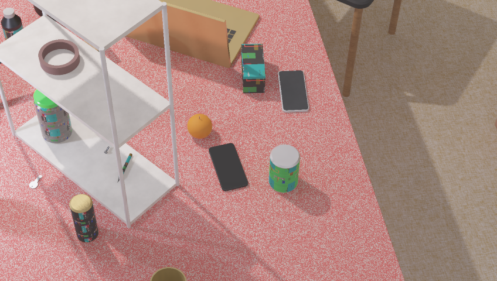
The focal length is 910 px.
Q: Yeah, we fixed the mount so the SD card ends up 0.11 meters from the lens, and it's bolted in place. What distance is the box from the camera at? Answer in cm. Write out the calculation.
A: True span ~ 13.8 cm
Endpoints: (251, 44), (254, 92)
Apparent span = sqrt((254 - 251)**2 + (92 - 44)**2) = 48 px
Depth = focal length * true span / apparent span = 910 * 13.8 / 48 = 261.6 cm
